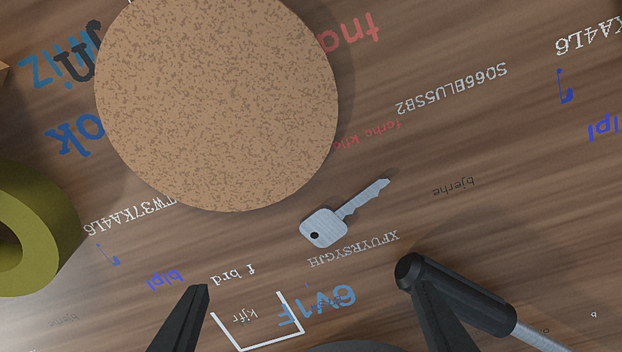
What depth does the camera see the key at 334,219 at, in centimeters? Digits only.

18.1

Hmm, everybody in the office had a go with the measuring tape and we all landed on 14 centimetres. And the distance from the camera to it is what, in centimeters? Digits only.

14

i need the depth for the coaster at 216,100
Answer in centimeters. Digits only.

11.9

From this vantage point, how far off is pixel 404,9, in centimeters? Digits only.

11

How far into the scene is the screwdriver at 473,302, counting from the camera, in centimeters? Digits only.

14.3

